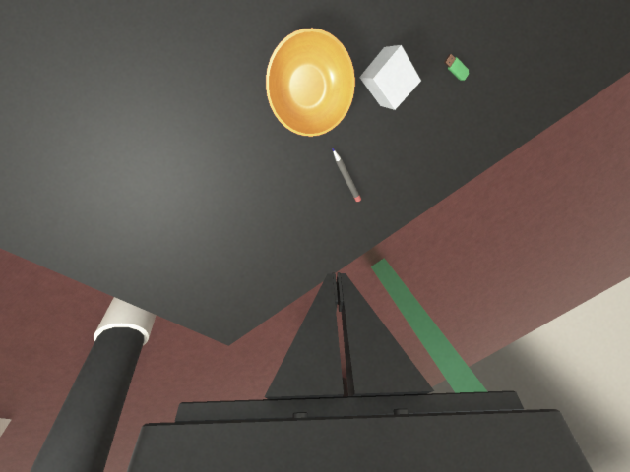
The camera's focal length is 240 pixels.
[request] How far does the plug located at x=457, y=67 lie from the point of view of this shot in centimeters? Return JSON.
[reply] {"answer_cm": 36.8}
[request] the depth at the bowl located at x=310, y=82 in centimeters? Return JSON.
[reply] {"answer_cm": 33.1}
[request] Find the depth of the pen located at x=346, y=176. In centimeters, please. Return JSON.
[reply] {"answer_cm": 41.9}
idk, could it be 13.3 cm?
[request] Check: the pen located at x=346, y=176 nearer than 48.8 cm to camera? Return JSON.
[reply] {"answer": true}
